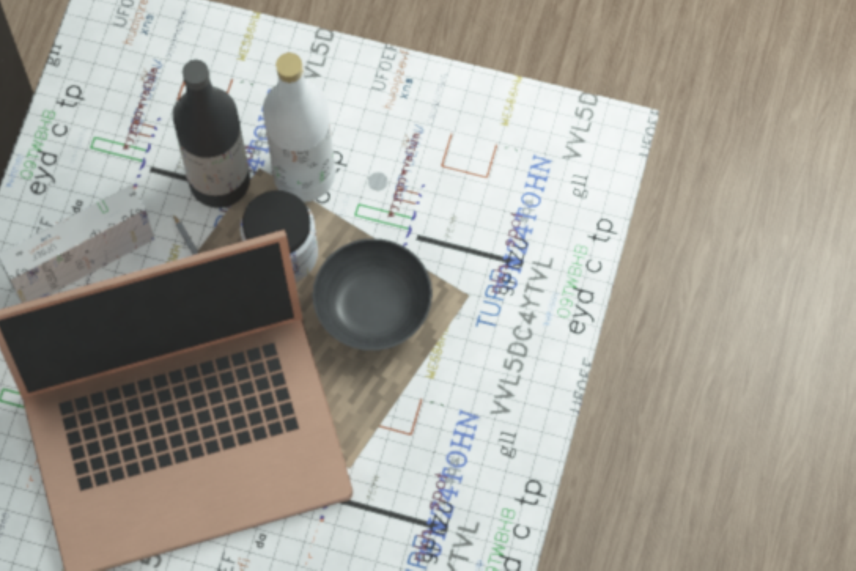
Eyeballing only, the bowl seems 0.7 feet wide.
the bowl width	0.5 feet
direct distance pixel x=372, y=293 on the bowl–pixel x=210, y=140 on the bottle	0.9 feet
